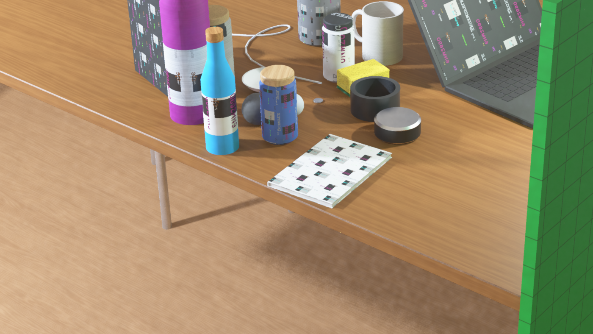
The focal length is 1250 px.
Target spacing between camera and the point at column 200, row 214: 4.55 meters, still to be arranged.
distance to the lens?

3.78 meters

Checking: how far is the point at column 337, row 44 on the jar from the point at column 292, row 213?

1.4 meters

